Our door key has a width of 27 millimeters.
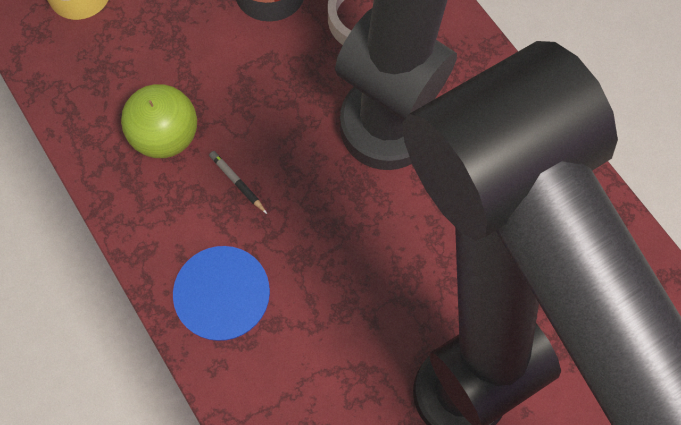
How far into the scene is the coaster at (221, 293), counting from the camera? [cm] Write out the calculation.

Actual span ≈ 10.3 cm
Edge pixels: (173, 293), (269, 293)
Span in pixels = 269 - 173 = 96 px
Focal length ≈ 790 px
Depth = focal length * actual span / span in pixels = 790 * 10.3 / 96 = 84.8 cm
